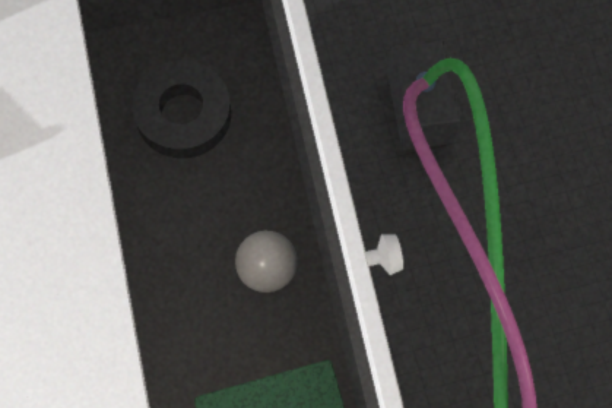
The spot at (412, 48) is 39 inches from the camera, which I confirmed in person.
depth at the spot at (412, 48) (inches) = 39
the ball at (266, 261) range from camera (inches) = 24.8
